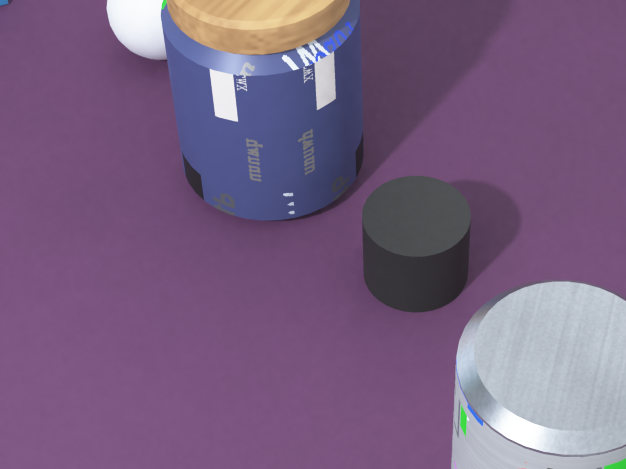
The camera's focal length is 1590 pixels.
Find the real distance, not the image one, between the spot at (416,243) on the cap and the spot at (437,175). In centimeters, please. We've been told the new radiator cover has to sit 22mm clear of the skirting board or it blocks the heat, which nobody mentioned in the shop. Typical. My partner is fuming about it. 6.9 centimeters
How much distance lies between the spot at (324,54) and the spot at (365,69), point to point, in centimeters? 11.2 centimeters
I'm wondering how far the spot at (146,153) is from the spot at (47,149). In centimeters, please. 4 centimeters
